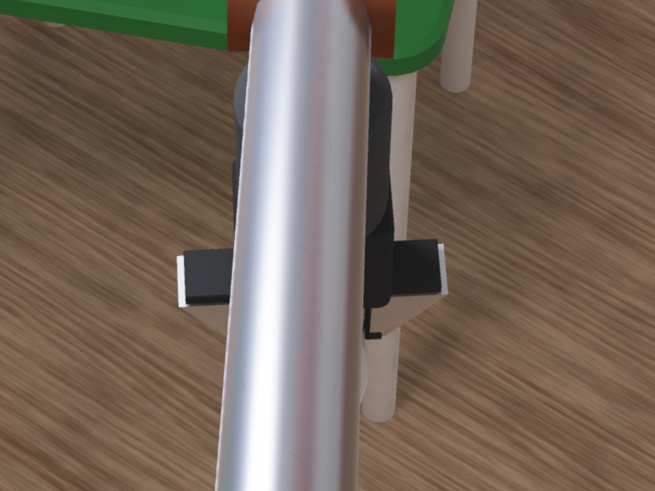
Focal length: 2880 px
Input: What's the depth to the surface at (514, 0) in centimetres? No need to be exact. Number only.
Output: 273
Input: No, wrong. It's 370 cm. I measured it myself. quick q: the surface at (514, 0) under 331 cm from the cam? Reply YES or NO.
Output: NO
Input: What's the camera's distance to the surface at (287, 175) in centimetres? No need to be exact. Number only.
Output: 120
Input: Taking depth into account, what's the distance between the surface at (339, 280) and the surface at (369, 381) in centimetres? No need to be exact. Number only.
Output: 207
